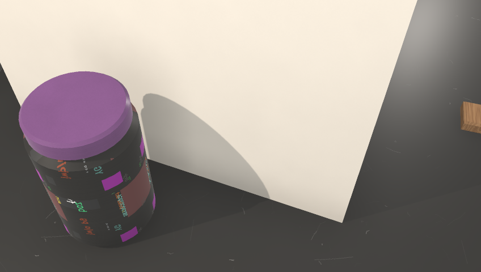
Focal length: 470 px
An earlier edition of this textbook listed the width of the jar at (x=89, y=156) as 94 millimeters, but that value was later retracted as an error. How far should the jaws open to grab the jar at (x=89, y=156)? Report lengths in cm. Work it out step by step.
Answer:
Depth ≈ 30.3 cm
Edges: (42, 181), (142, 135)
Span in pixels = √((142 − 42)² + (181 − 135)²) = 110 px
True span = depth × span in pixels ÷ focal length = 30.3 × 110 ÷ 470 = 7.1 cm
